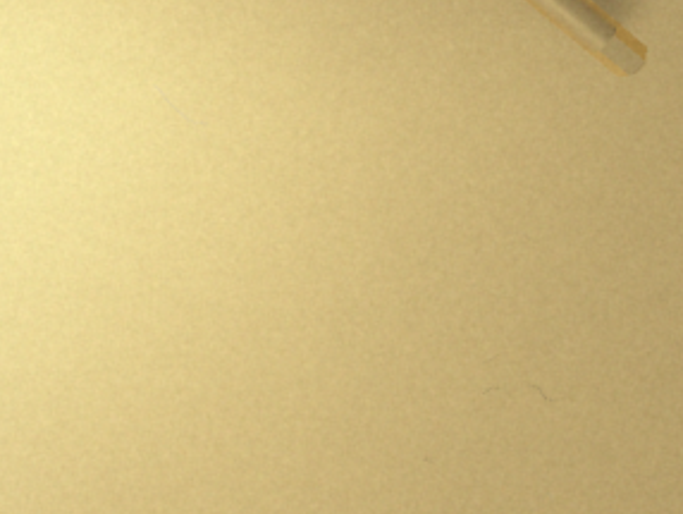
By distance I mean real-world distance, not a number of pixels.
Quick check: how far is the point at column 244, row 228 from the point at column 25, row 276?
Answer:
0.053 metres
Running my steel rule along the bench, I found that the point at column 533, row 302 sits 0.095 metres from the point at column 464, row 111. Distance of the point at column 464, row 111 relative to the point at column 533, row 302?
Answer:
0.095 metres
